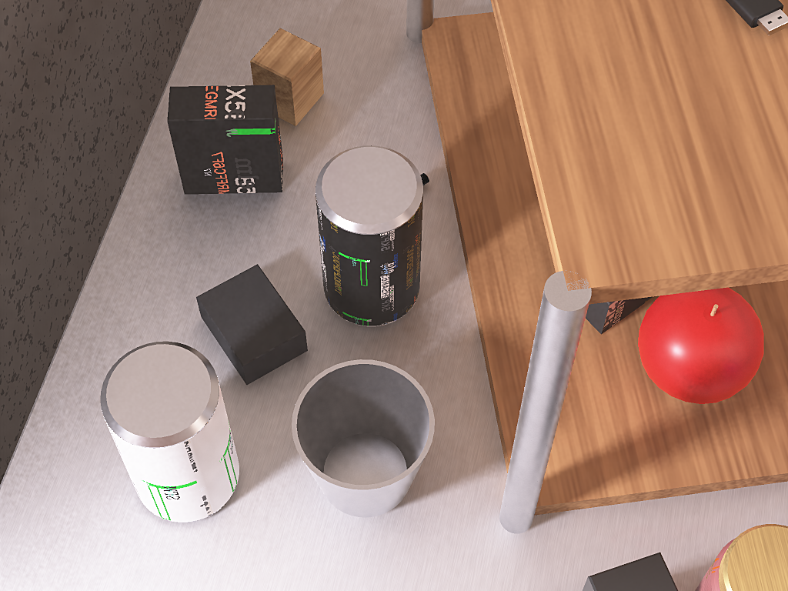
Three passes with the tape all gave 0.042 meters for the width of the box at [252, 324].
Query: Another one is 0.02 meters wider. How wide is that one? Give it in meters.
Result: 0.062 meters
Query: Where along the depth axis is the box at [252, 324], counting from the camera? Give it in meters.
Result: 0.714 meters
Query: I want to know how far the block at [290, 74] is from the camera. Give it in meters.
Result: 0.777 meters
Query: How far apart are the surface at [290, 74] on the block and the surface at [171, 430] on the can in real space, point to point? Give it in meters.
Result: 0.267 meters
